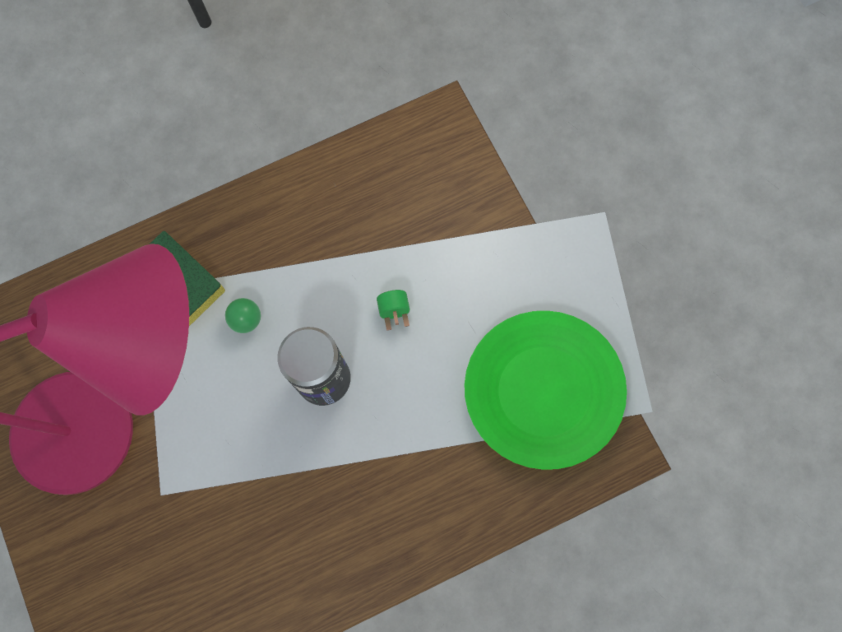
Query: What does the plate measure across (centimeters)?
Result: 18.7
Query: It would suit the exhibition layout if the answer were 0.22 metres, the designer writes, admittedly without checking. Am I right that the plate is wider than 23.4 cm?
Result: No
